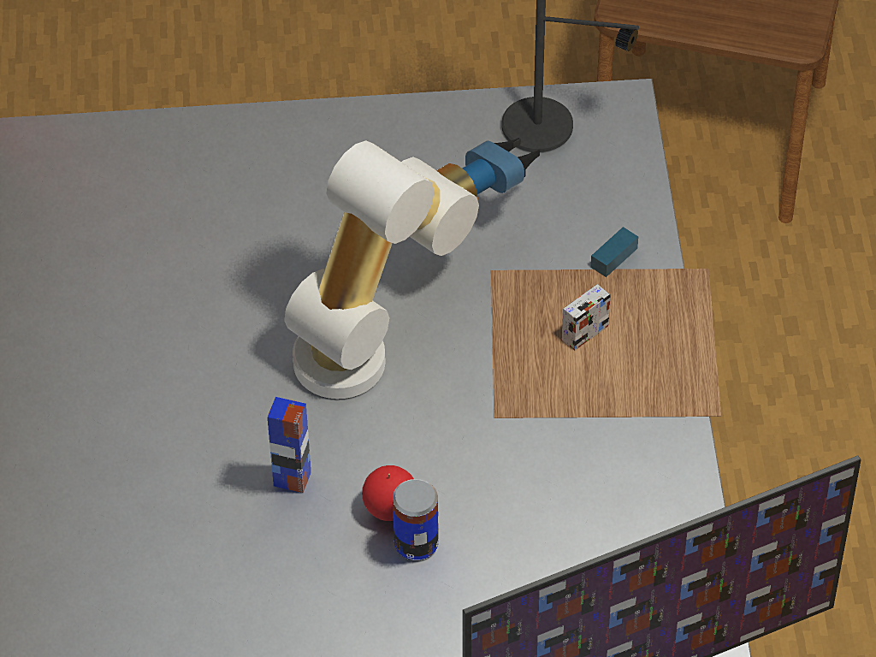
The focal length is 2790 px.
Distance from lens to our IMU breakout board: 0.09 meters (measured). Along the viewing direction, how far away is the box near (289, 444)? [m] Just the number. 4.13
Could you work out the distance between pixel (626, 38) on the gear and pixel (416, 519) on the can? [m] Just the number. 0.87
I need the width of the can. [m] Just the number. 0.06
